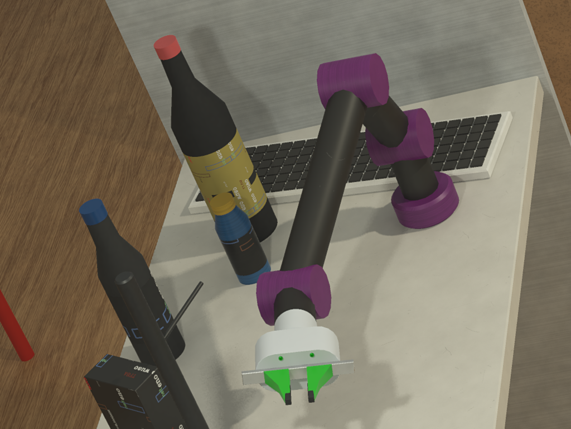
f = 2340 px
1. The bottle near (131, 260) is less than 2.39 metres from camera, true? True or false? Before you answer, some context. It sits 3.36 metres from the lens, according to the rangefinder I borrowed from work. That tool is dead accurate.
False
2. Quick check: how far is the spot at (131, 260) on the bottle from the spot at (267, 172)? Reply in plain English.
0.45 metres
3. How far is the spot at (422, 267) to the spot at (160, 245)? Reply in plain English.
Straight line: 0.51 metres.
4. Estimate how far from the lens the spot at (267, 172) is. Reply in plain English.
The depth is 3.75 metres.
